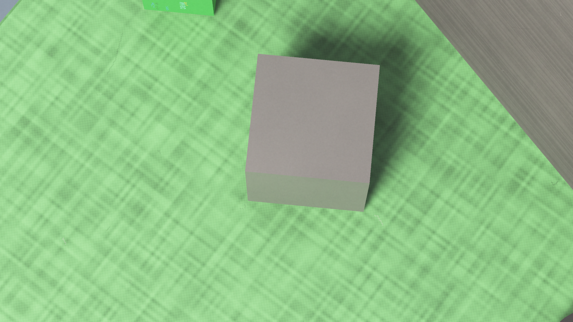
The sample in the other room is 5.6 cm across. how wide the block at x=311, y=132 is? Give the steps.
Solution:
Distance ≈ 74.8 cm
Edge pixels: (250, 126), (373, 138)
Size in pixels = √((373 - 250)² + (138 - 126)²) = 124 px
Focal length ≈ 1580 px
True size = distance × size in pixels / focal length = 74.8 × 124 / 1580 = 5.9 cm
